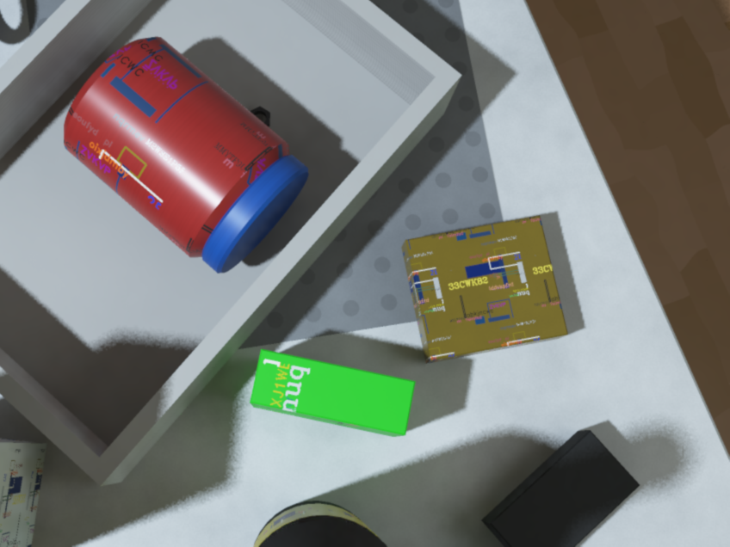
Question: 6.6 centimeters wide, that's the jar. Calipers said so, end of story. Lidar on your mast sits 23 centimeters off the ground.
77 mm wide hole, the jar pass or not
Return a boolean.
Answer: true

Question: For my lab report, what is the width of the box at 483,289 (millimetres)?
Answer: about 66 mm

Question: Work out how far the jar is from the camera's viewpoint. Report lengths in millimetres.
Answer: about 480 mm

